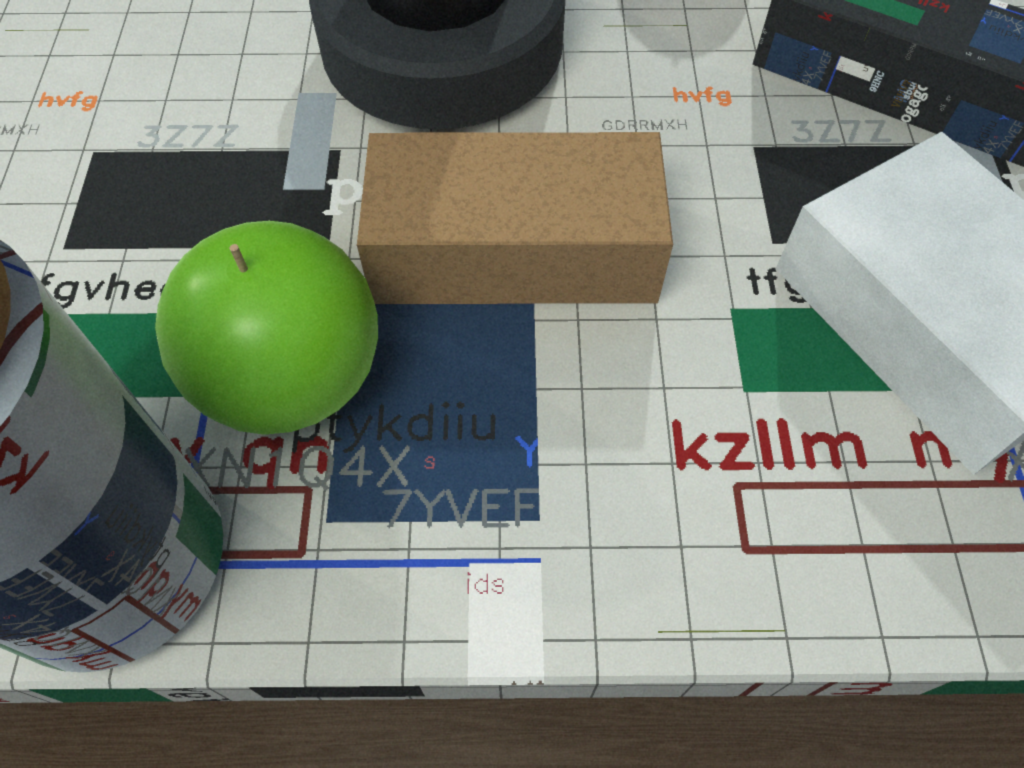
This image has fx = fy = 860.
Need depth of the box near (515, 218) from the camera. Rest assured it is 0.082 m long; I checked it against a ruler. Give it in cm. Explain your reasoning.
Physical size = 8.2 cm, as given
Endpoints: (360, 217), (669, 217)
Size in pixels = 669 - 360 = 309 px
Depth = focal length * physical size / size in pixels = 860 * 8.2 / 309 = 22.8 cm
